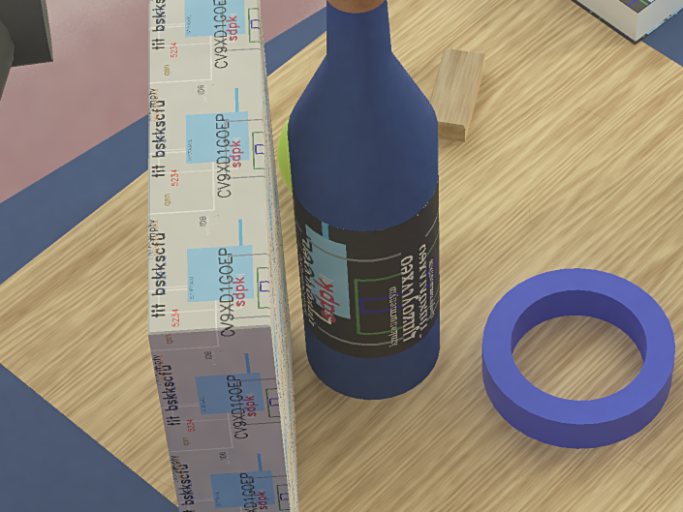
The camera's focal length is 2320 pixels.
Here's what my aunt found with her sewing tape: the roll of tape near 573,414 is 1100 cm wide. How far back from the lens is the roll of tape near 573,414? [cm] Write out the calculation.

1100 cm can't be right, so I'll go by the picture.
Actual span ≈ 10.5 cm
Opposite edges: (483, 354), (673, 362)
Span in pixels = √((673 - 483)² + (362 - 354)²) = 190 px
Depth = focal length · actual span / span in pixels = 2320 · 10.5 / 190 = 128.2 cm
